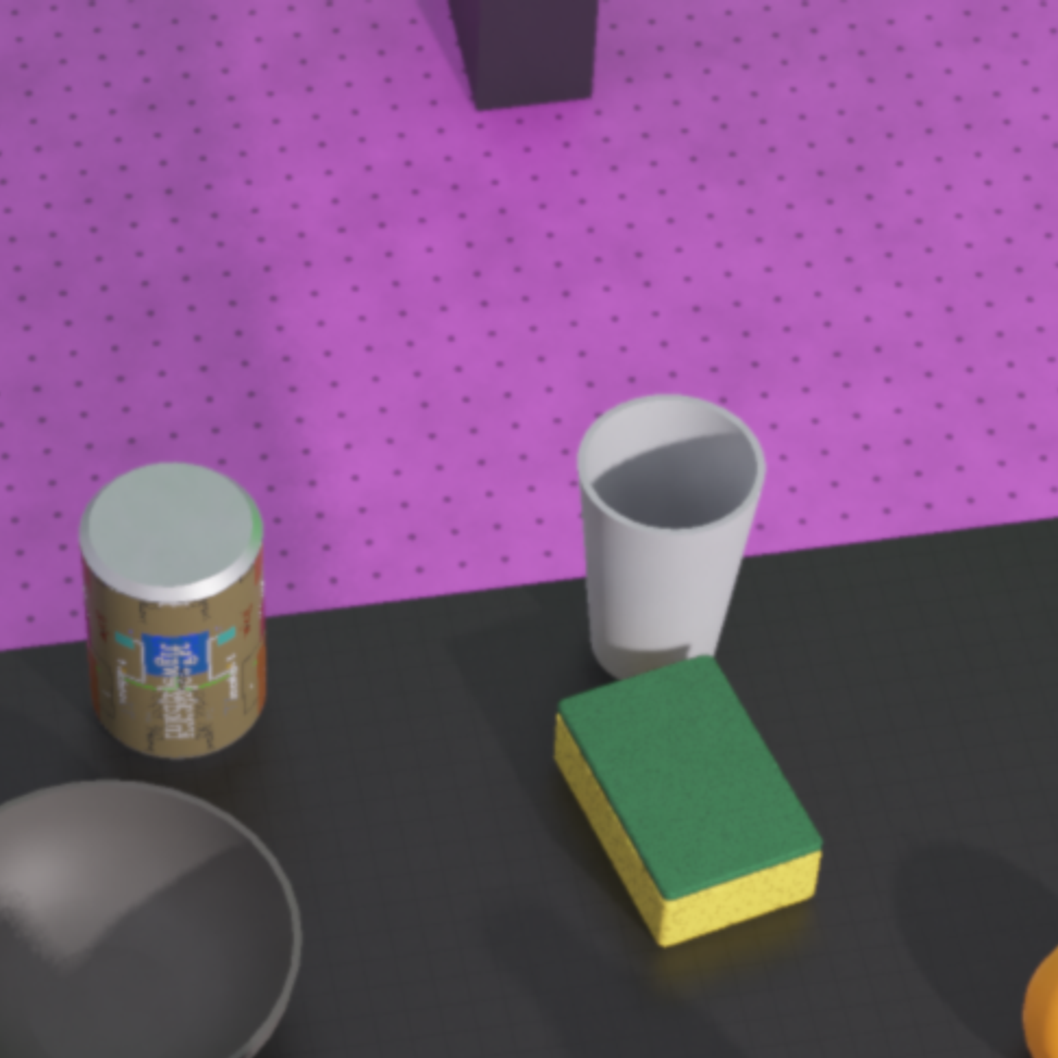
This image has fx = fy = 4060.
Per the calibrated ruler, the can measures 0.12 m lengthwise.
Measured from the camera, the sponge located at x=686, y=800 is 1.59 m away.
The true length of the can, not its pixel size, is 0.12 m.
